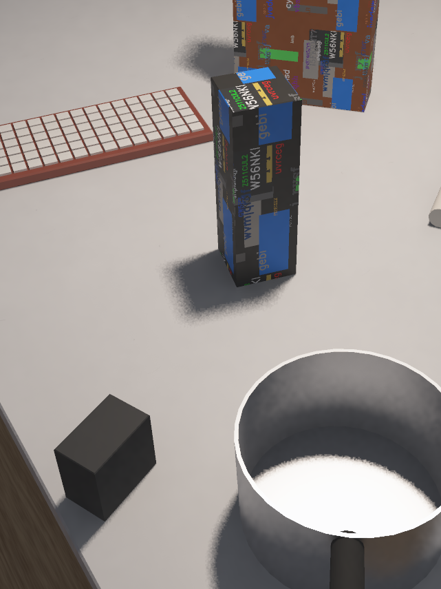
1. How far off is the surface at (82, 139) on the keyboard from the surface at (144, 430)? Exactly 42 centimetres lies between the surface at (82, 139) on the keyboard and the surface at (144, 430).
42 centimetres.
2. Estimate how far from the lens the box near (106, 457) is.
53.7 centimetres.
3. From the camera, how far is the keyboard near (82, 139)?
88.6 centimetres.
